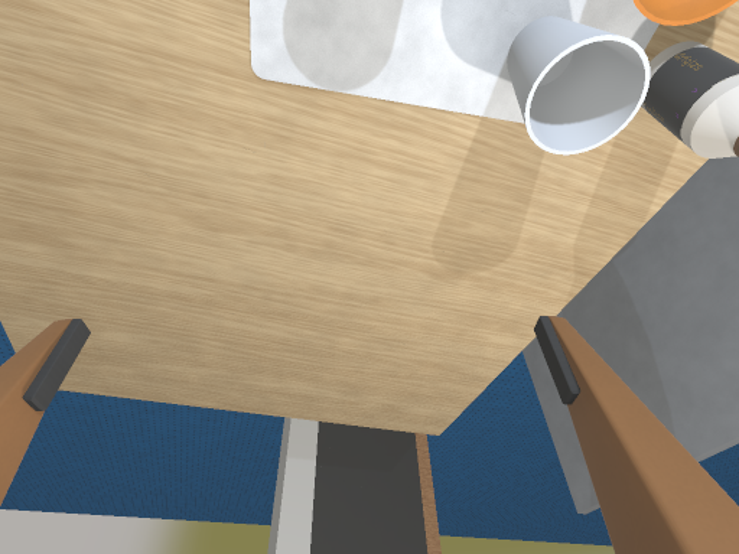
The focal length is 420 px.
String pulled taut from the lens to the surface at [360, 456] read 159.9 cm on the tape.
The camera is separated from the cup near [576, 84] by 29.3 cm.
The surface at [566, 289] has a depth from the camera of 48.1 cm.
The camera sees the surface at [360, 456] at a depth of 159.9 cm.
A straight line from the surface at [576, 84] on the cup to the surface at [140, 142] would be 33.8 cm long.
